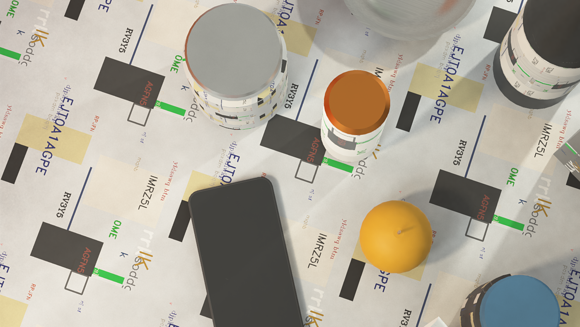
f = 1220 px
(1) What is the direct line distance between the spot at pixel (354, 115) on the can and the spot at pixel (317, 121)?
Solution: 13.8cm
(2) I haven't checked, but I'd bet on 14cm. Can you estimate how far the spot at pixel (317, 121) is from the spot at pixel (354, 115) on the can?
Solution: 13.8cm
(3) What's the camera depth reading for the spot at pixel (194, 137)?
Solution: 109.9cm
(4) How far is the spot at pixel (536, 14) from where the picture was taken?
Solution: 91.9cm
